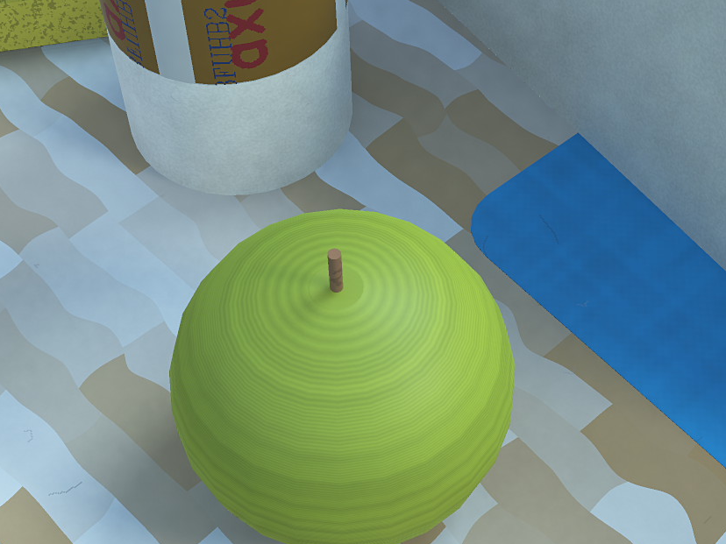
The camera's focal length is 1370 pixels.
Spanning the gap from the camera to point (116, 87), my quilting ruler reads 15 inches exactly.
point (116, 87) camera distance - 15 inches
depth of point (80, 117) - 14.7 inches
